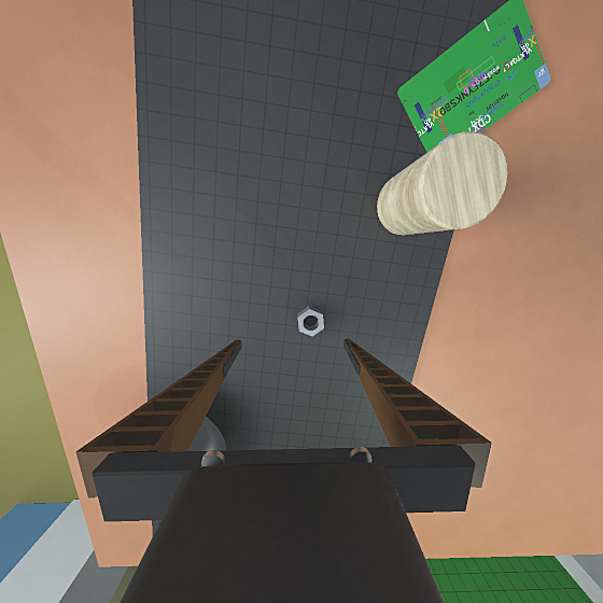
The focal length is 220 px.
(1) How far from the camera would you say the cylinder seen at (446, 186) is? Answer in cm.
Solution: 10.4 cm
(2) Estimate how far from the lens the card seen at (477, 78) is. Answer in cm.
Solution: 14.3 cm
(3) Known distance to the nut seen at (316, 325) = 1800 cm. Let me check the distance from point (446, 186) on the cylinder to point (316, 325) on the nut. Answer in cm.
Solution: 11.7 cm
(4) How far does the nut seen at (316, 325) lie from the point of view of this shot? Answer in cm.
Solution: Roughly 17.6 cm. The 1800 cm figure must have the wrong number or unit.
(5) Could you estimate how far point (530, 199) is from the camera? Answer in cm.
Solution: 16.4 cm
